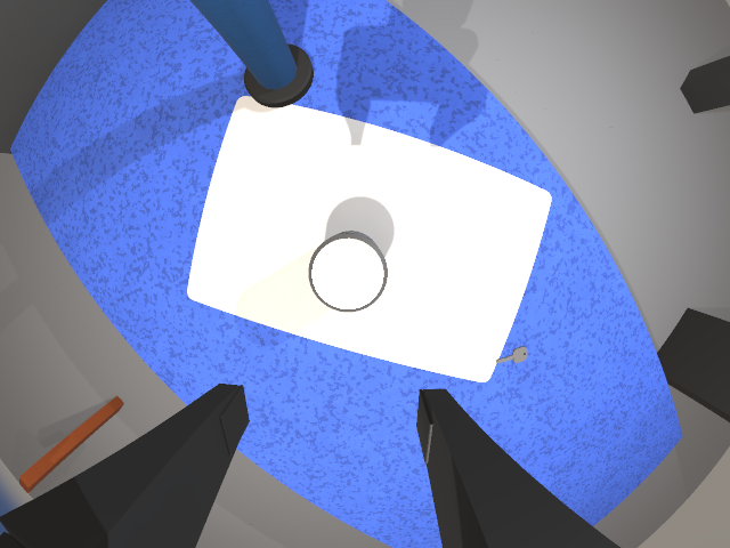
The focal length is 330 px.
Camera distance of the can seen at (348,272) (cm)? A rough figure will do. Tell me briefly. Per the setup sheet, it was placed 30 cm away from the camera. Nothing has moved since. Based on your figure, 30 cm.
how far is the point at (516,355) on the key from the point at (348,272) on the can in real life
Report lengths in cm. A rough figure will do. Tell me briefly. 29 cm
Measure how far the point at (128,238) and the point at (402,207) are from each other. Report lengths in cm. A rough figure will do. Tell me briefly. It comes to 40 cm.
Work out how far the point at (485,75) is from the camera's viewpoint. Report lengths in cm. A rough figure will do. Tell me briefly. 115 cm.
